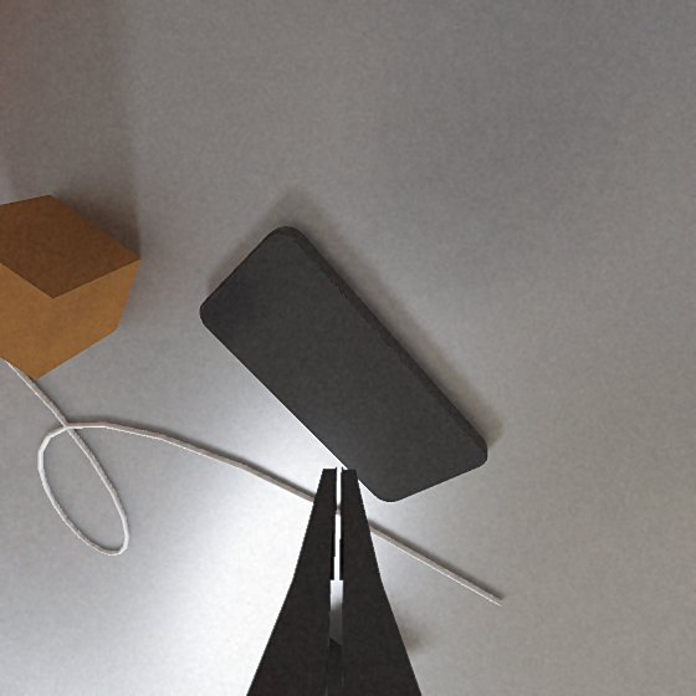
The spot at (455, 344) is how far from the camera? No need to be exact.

Approximately 20 centimeters

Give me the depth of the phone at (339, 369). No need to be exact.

Approximately 21 centimeters

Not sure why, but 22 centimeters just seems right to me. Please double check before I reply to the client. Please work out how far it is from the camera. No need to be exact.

Approximately 21 centimeters

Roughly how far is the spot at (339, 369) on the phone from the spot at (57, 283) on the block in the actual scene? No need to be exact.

Approximately 13 centimeters

